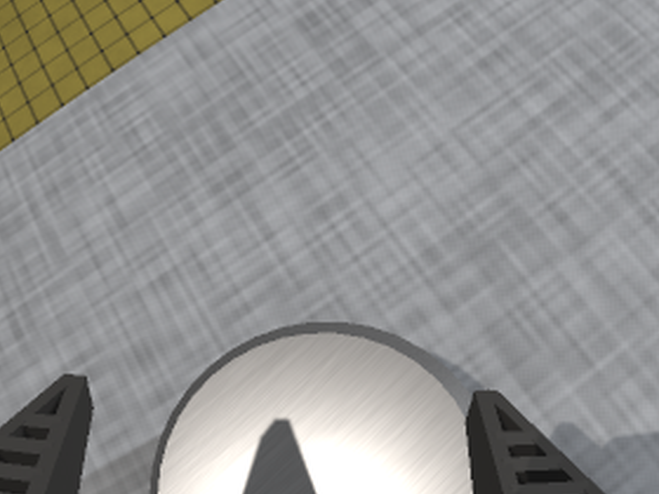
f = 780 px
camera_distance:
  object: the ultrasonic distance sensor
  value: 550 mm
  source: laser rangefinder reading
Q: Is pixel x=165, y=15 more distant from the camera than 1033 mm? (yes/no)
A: yes
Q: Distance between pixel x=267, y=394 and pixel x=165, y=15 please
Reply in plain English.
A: They're about 1249 mm apart.
